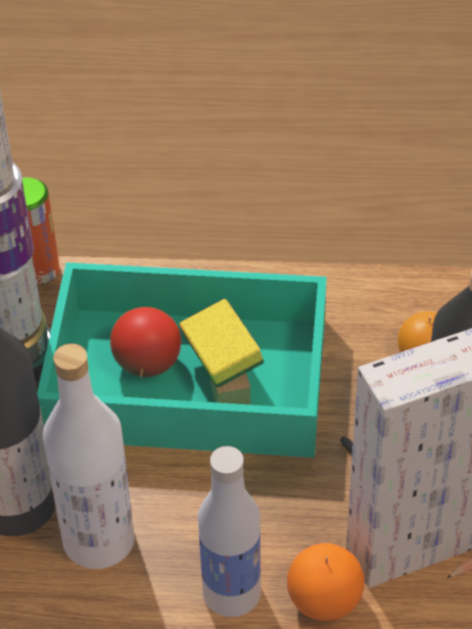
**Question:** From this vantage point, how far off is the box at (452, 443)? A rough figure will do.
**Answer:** Roughly 1.5 metres from the viewpoint.

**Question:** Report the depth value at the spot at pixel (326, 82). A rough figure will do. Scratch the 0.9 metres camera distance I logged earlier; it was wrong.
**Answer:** About 3.2 metres from the camera.

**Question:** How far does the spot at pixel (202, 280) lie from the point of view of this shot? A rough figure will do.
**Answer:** About 1.8 metres.

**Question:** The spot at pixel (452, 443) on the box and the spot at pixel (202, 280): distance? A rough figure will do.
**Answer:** About 0.4 metres apart.

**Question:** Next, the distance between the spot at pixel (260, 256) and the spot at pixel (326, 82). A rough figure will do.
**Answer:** Roughly 0.5 metres in a straight line.

